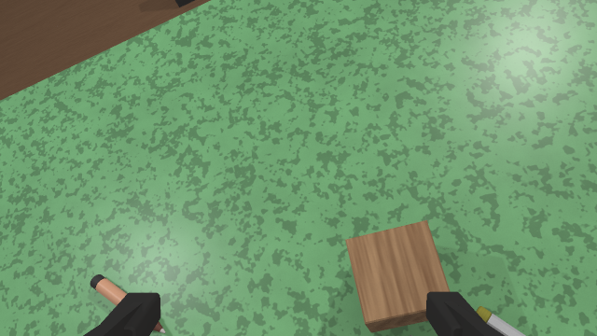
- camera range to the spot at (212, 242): 0.42 metres
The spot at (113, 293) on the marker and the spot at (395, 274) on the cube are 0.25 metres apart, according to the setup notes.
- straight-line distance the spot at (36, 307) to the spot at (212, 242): 0.18 metres
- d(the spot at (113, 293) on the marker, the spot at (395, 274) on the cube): 0.25 metres
